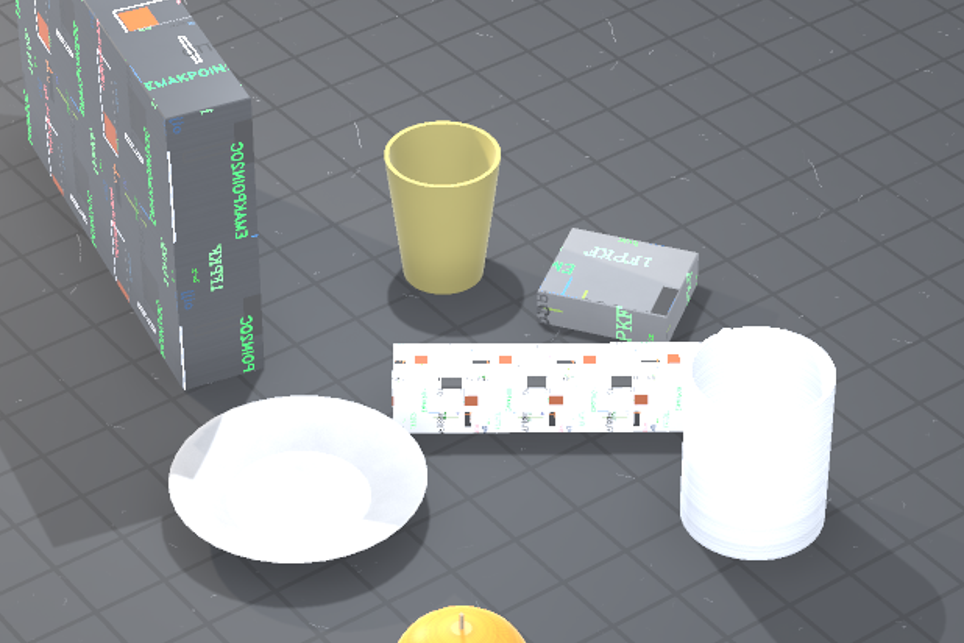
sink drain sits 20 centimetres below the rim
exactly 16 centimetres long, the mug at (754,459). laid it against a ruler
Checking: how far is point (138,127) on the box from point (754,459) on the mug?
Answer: 50 centimetres
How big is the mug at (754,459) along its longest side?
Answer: 16 centimetres
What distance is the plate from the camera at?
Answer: 233 centimetres
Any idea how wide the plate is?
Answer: 18 centimetres
